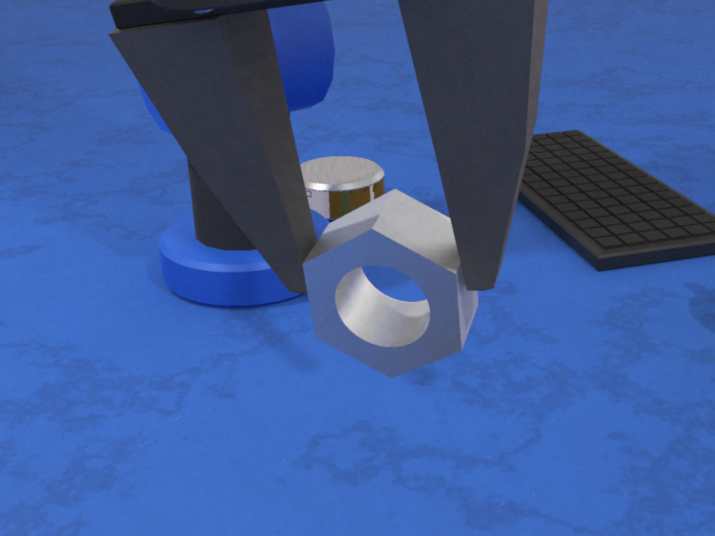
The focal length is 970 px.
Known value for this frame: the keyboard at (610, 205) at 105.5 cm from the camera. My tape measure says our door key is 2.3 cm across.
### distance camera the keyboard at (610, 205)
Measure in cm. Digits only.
105.5

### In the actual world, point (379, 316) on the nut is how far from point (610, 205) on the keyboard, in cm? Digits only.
78.2

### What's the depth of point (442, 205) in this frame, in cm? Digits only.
113

